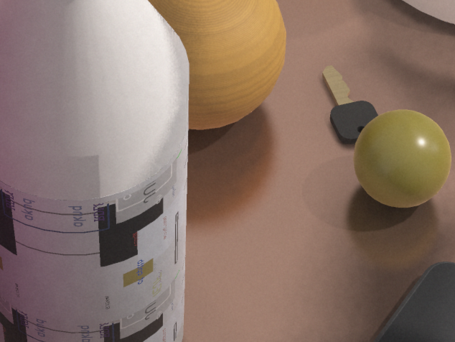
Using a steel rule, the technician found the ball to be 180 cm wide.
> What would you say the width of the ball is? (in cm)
That 180 cm doesn't fit this picture. I'd estimate 4 cm.
